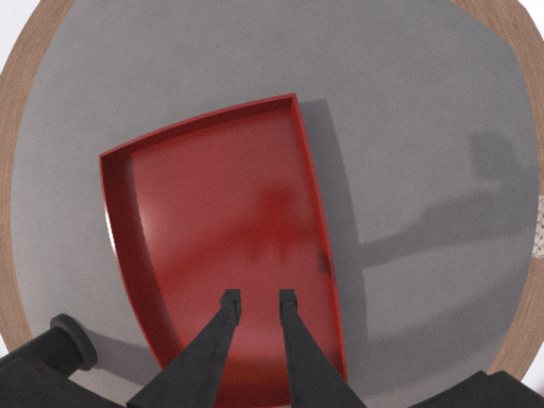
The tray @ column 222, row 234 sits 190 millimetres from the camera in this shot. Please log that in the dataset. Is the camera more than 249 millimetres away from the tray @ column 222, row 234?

No.

